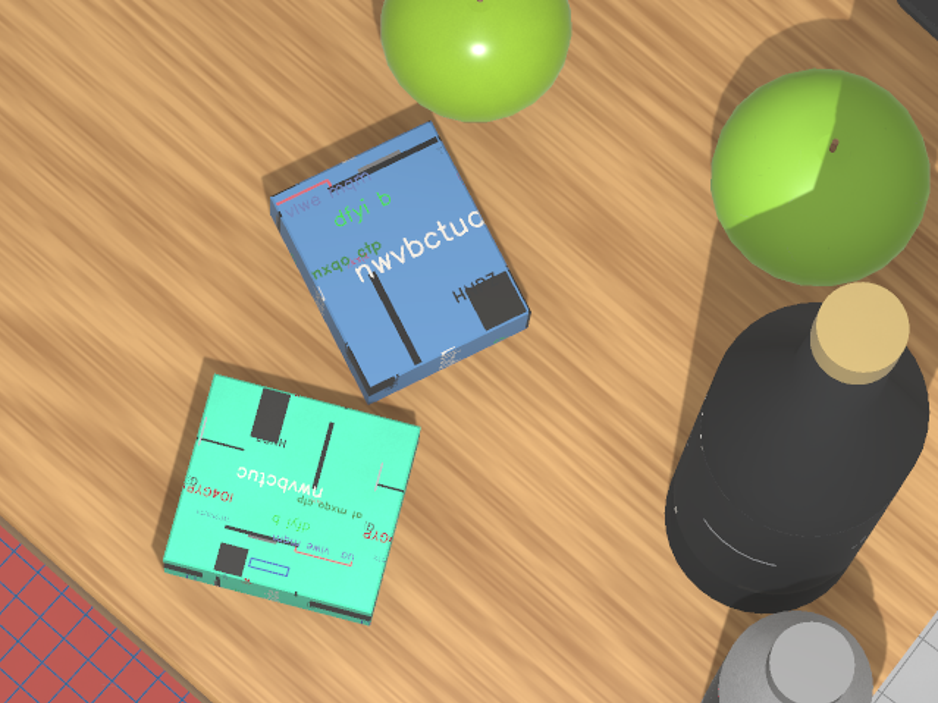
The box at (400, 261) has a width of 0.07 m.
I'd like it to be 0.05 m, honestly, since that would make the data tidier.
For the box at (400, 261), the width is 0.07 m.
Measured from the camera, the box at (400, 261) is 1.73 m away.
